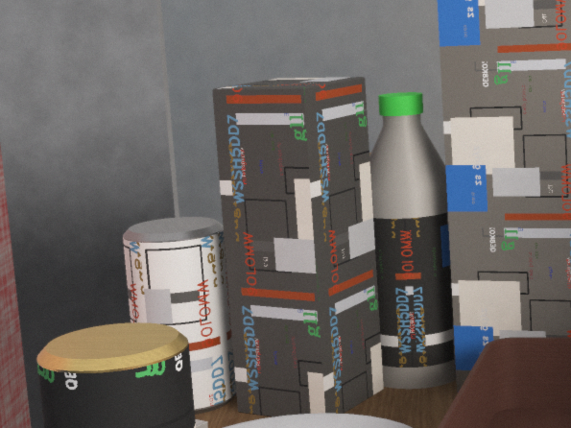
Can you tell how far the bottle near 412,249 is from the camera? around 85.3 centimetres
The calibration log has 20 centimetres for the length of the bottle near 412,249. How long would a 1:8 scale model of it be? 2.5 centimetres
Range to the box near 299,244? around 79.1 centimetres
